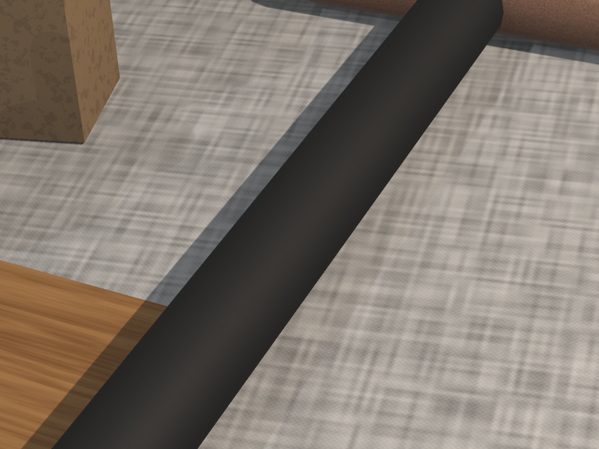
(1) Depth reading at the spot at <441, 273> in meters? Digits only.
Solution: 0.425
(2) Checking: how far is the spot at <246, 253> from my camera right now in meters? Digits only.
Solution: 0.393
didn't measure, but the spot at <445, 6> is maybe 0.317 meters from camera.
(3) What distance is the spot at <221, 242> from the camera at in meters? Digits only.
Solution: 0.401
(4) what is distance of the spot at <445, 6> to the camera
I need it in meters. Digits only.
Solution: 0.487
